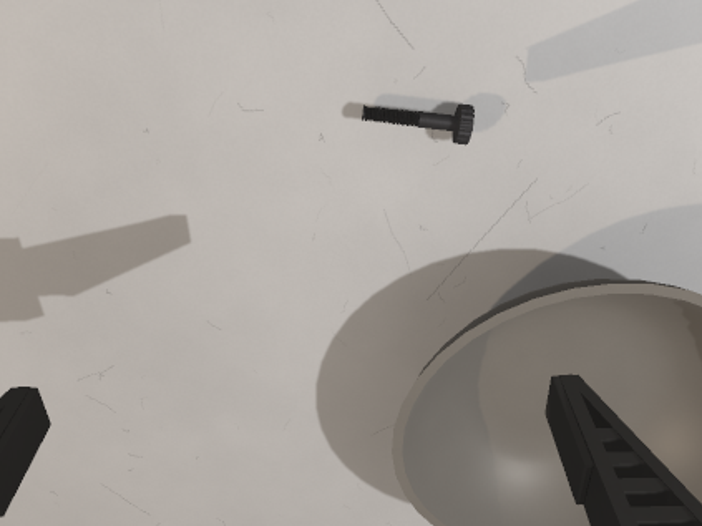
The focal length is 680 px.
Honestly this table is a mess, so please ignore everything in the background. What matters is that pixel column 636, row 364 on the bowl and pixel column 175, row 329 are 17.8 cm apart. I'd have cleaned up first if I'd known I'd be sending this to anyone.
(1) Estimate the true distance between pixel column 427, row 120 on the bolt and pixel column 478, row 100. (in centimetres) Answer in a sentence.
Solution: I get 1.9 cm.
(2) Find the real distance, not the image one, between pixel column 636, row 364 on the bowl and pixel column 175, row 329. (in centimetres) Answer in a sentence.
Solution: It's 17.8 cm, as stated.
